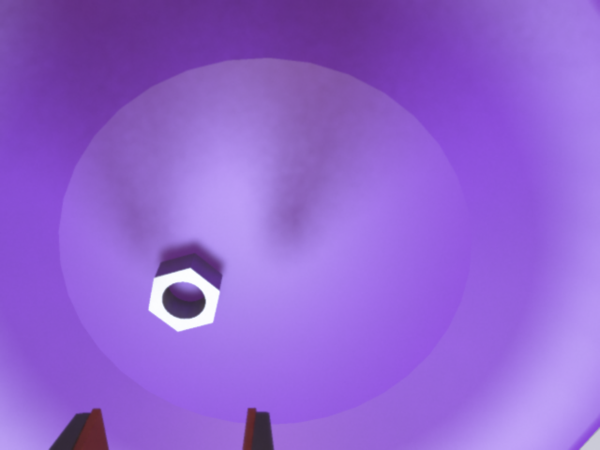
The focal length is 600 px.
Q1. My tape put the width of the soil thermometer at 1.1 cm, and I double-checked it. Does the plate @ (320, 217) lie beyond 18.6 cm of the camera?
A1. No.

